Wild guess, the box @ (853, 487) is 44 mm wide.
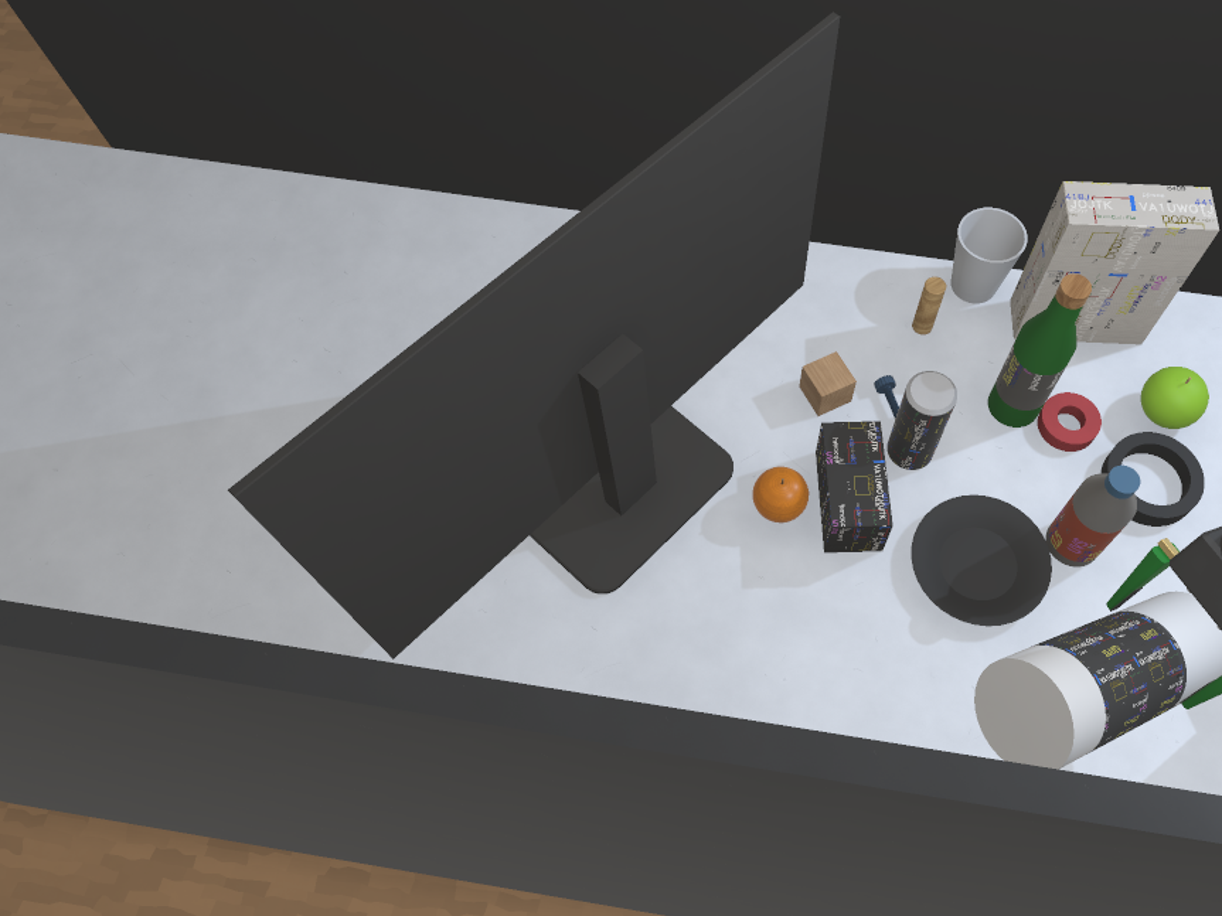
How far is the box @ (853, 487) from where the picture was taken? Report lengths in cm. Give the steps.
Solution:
Physical size ≈ 7.1 cm
Edge pixels: (818, 489), (886, 483)
Apparent size = √((886 − 818)² + (489 − 483)²) = 68 px
Focal length ≈ 1040 px
Distance from the camera = focal length × physical size ÷ apparent size = 1040 × 7.1 ÷ 68 = 108.6 cm
